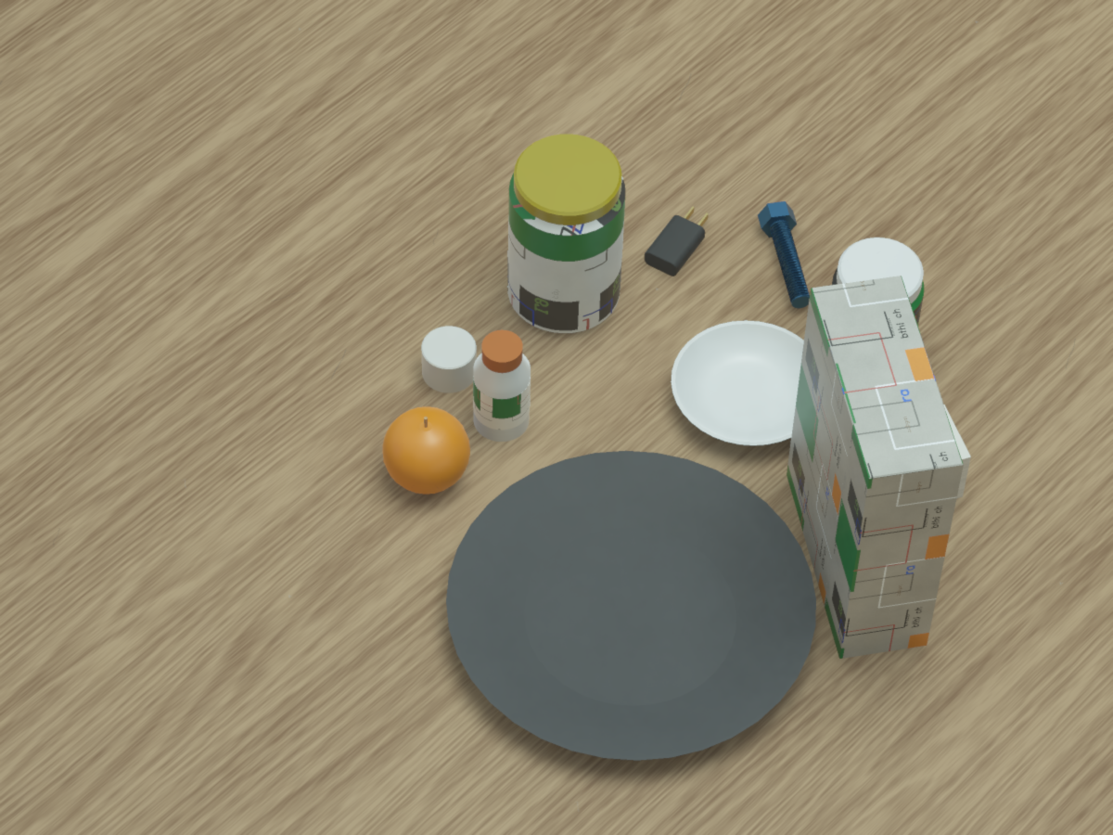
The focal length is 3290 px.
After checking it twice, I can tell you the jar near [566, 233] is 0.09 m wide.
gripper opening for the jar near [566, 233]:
0.09 m.
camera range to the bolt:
2.71 m.
